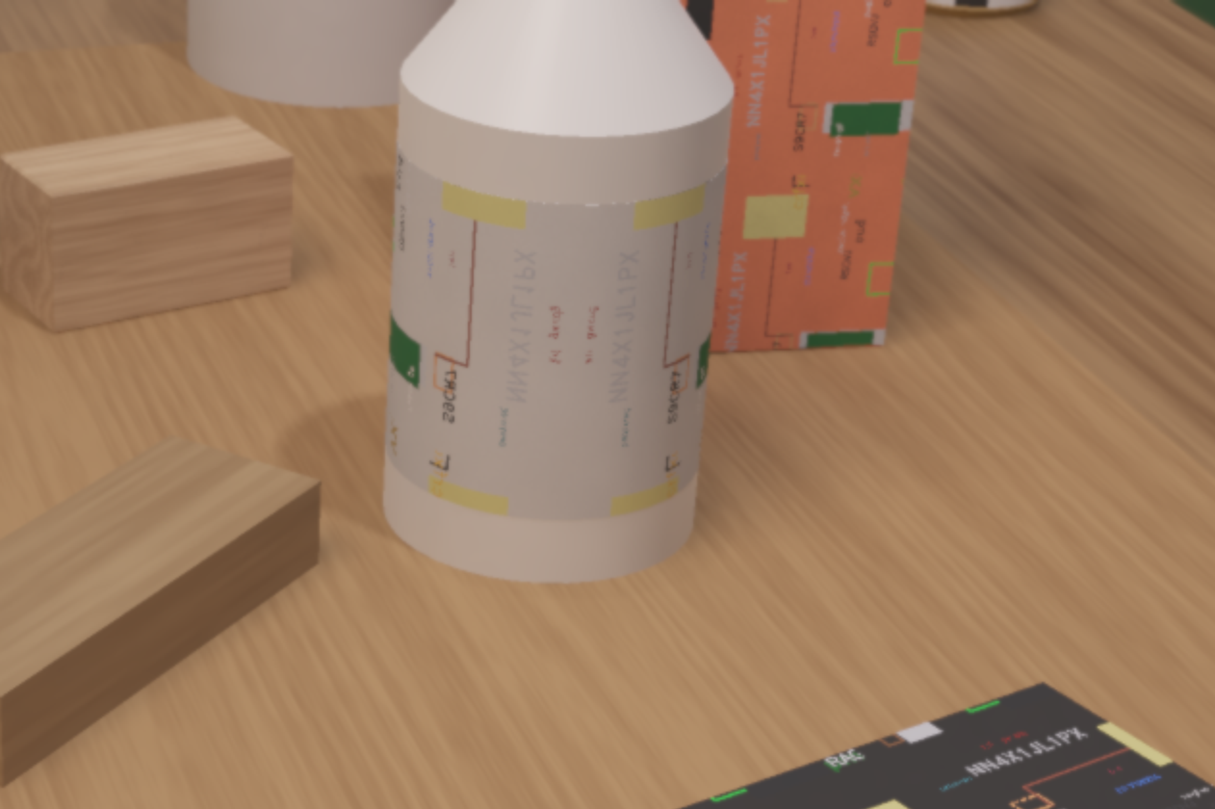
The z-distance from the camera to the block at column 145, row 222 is 759 mm.
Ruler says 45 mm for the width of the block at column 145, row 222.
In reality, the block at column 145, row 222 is 45 mm wide.
